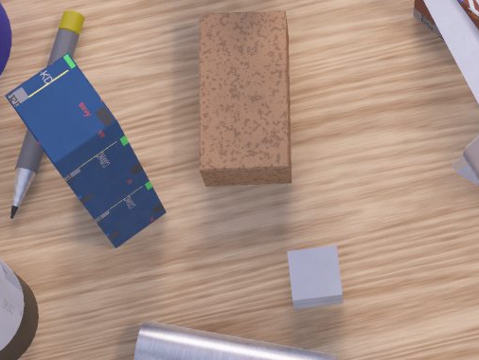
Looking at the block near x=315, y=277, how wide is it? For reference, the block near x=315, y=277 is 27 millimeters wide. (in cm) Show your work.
True span = 2.7 cm (your figure)
Answer: 2.7 cm
